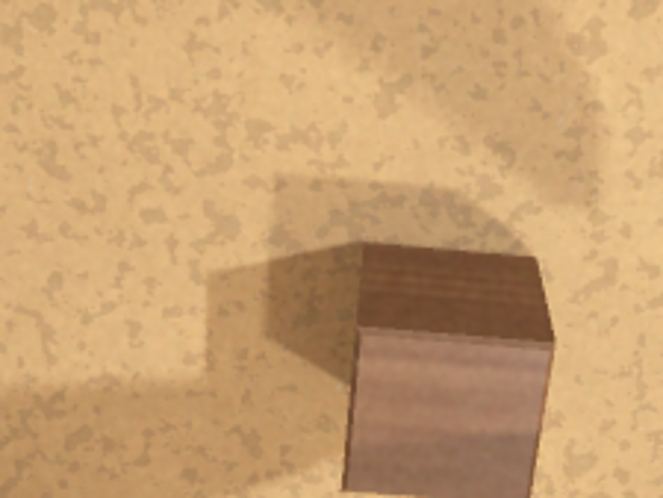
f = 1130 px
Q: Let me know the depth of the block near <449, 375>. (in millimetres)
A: That's 159 millimetres.
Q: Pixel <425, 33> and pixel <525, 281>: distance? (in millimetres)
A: Roughly 41 millimetres in a straight line.
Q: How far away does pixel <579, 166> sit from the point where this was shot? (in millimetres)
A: 173 millimetres, roughly.
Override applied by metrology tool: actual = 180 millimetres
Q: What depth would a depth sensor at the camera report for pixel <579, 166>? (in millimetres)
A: You said it's 180 millimetres.
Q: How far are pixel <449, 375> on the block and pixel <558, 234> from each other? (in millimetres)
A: It comes to 36 millimetres.
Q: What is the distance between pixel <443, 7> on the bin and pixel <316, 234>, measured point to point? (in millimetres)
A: Straight line: 44 millimetres.
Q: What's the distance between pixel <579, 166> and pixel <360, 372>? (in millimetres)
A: Straight line: 49 millimetres.
